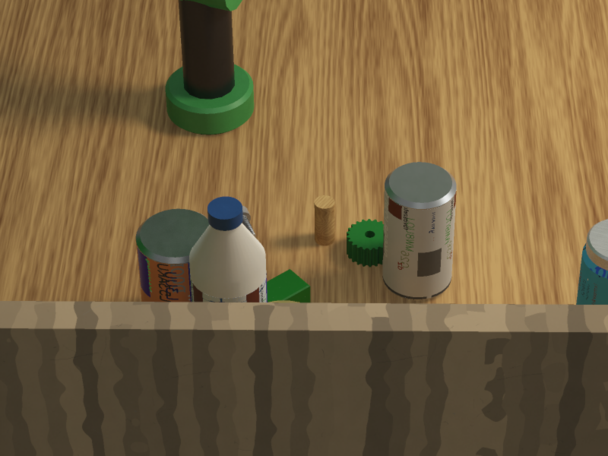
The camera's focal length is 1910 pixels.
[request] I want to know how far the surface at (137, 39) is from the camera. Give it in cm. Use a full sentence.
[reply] The surface at (137, 39) sits 212.9 cm from the camera.
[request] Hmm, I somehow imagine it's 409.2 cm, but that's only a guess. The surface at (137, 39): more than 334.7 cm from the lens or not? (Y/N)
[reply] N
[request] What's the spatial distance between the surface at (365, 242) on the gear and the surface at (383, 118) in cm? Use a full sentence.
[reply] As the crow flies, the surface at (365, 242) on the gear to the surface at (383, 118) is 22.4 cm.
